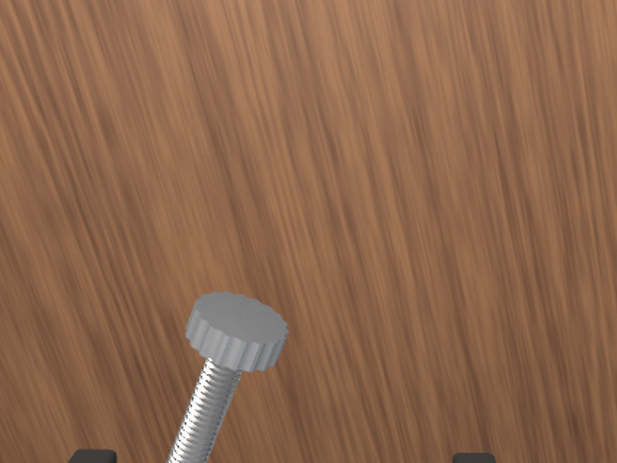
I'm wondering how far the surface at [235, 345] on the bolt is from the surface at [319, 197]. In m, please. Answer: Around 0.05 m
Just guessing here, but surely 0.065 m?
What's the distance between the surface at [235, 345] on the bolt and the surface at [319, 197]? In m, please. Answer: Around 0.05 m
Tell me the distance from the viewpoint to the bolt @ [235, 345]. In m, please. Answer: Around 0.169 m
